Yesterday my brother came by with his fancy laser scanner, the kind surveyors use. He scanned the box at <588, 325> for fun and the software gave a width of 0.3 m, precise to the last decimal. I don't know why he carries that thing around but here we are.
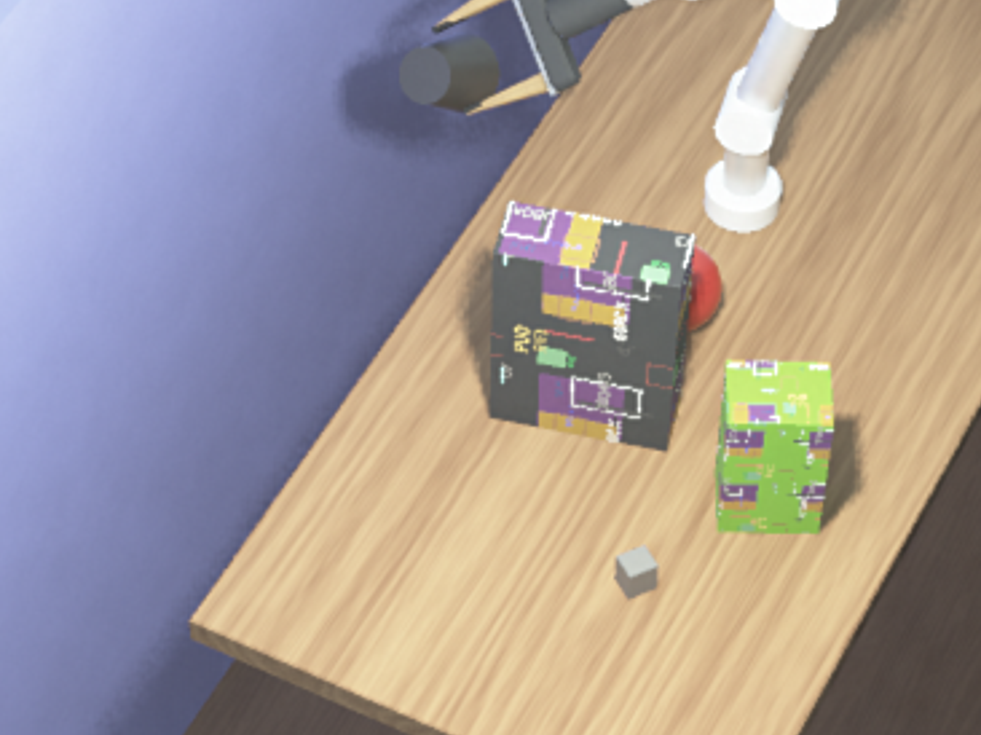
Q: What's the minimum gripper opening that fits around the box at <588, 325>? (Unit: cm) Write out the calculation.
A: Physical size = 30.0 cm (from the question)
There's nothing to calculate: the width is 30.0 cm.
